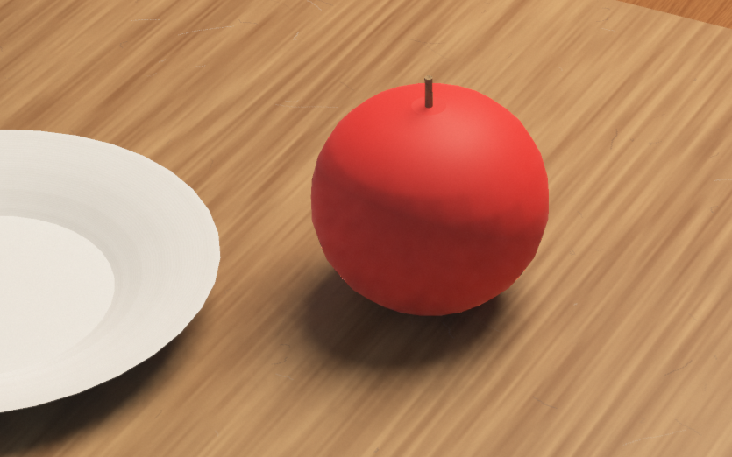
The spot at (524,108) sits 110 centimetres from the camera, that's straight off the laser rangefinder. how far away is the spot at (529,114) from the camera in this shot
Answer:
~109.6 centimetres
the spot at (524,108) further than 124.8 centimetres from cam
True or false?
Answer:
False
